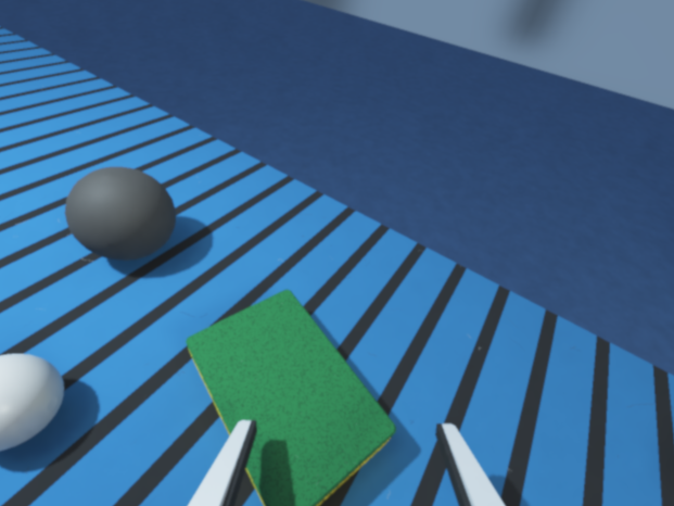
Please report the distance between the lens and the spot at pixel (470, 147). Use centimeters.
204.8 cm

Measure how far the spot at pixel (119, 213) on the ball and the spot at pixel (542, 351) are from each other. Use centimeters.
30.5 cm

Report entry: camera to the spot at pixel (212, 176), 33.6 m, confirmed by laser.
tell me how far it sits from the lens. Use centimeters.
I think there's been a mix-up: it looks like 33.6 cm, not 33.6 m.

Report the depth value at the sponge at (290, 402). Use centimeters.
16.8 cm

